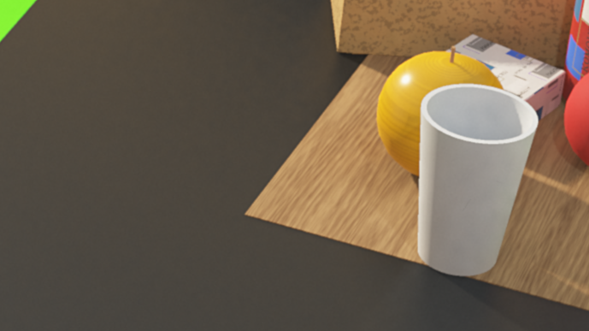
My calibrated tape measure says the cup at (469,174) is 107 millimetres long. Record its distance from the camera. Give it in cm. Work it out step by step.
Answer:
Real span ≈ 10.7 cm (as stated)
Edge pixels: (475, 273), (479, 85)
Apparent span = √((479 − 475)² + (273 − 85)²) = 188 px
Focal length ≈ 2090 px
Depth = focal length × real span ÷ apparent span = 2090 × 10.7 ÷ 188 = 119.0 cm
